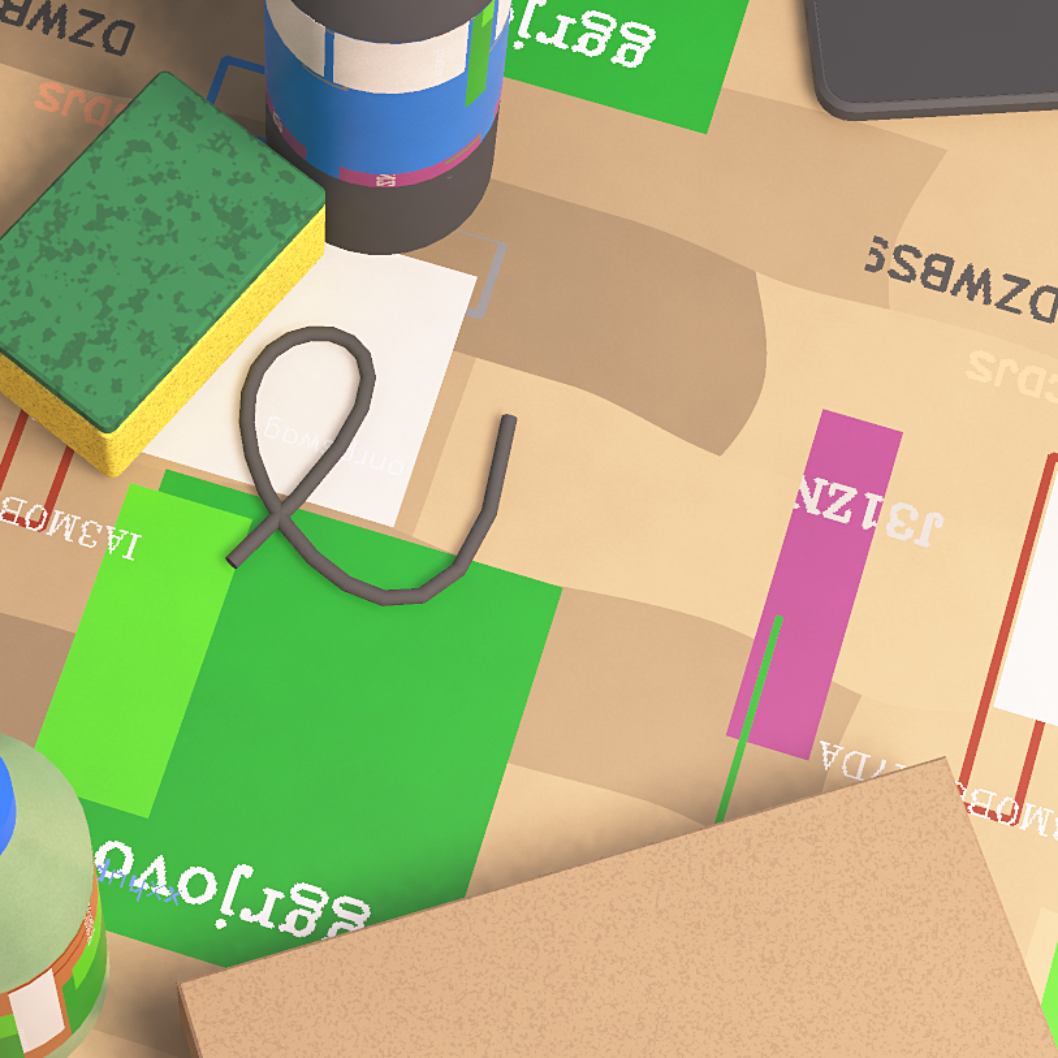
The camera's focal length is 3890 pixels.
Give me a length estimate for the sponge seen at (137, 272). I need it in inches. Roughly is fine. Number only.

4

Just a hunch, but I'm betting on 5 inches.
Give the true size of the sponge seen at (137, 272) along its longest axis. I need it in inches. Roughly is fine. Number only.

4

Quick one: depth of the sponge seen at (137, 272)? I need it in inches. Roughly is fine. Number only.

38

